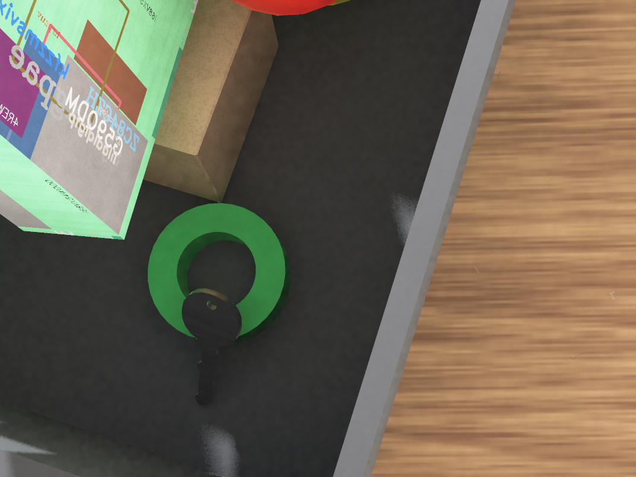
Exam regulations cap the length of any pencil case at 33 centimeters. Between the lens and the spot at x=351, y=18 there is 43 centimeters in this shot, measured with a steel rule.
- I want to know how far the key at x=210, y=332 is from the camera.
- 38 centimeters
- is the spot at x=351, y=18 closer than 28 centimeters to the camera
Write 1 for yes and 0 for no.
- 0
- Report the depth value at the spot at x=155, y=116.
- 33 centimeters
